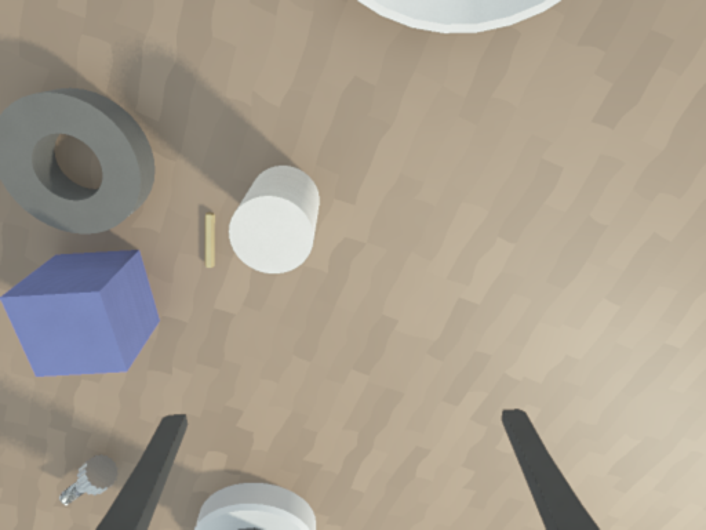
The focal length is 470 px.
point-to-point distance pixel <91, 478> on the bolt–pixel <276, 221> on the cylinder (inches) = 9.5
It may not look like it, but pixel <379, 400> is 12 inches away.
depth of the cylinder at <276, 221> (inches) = 7.7
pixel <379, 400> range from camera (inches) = 12
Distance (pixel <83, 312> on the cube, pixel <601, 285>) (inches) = 10.8
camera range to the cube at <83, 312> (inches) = 8.6
